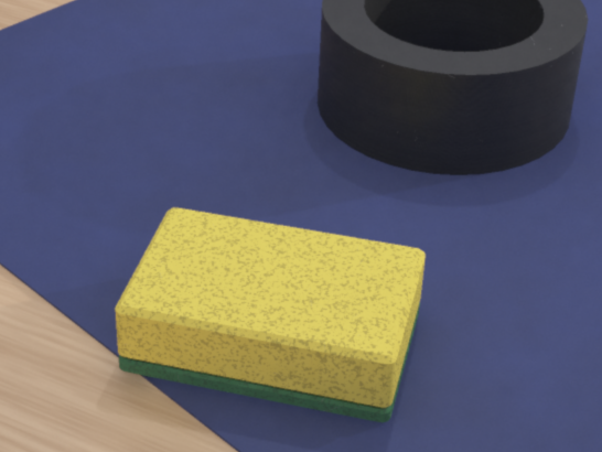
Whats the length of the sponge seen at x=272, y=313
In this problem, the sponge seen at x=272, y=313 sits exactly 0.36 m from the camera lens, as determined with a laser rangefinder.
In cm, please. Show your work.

Distance from the camera = 36.0 cm (from the question)
Edges: (130, 282), (412, 338)
Apparent size = sqrt((412 - 130)**2 + (338 - 282)**2) = 288 px
Focal length ~ 1370 px
Real size = distance from the camera * apparent size / focal length = 36.0 * 288 / 1370 = 7.6 cm
